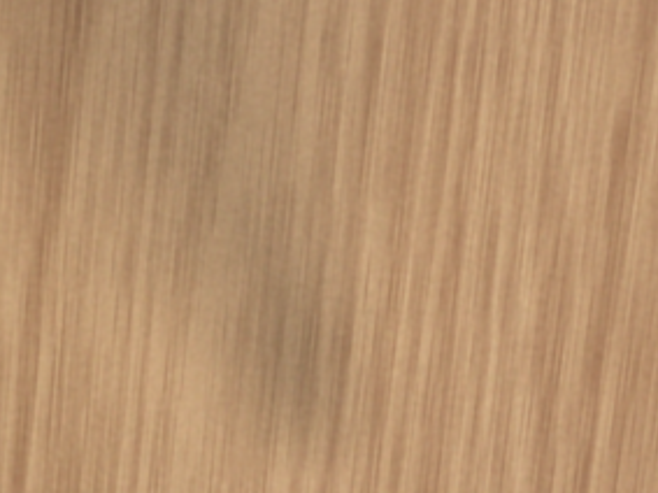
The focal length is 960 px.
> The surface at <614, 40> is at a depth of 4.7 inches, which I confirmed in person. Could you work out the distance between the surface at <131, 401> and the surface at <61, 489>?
0.6 inches
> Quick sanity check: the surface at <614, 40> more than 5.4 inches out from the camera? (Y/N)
N
